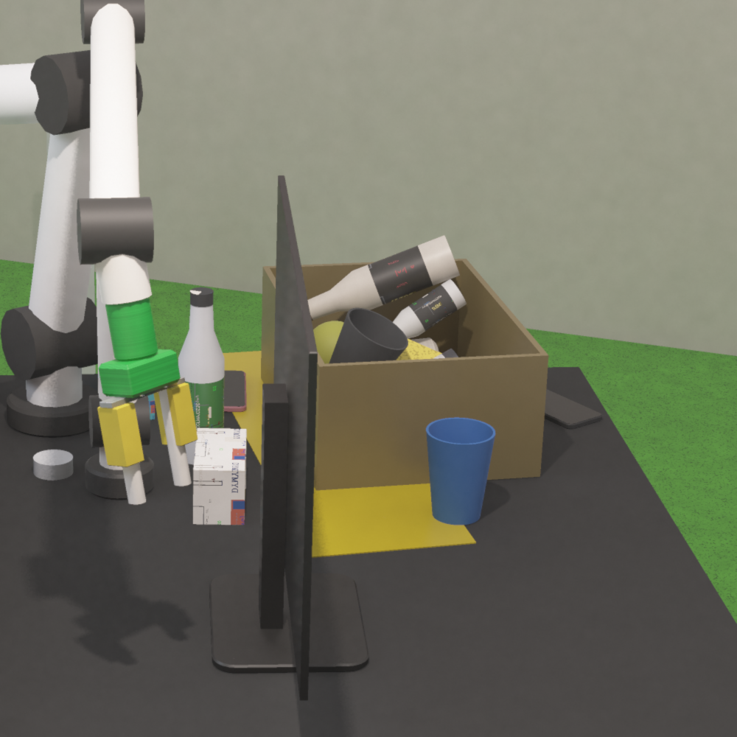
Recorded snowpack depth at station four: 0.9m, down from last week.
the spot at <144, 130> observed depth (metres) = 6.1
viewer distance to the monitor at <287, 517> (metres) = 2.3
